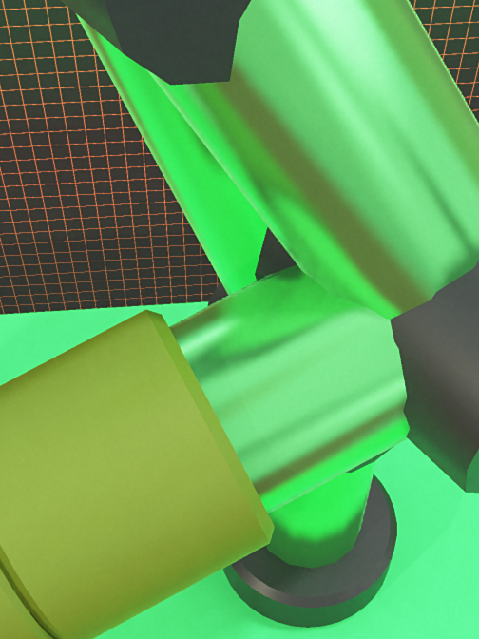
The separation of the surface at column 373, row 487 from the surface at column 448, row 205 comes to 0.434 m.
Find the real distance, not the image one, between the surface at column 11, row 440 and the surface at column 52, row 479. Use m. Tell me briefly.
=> It comes to 0.018 m.
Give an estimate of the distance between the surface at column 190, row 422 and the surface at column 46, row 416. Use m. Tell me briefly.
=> 0.042 m
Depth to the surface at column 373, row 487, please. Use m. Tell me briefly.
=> 0.707 m.
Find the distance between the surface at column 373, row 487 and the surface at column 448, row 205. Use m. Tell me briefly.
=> No need to estimate: it's 0.434 m.
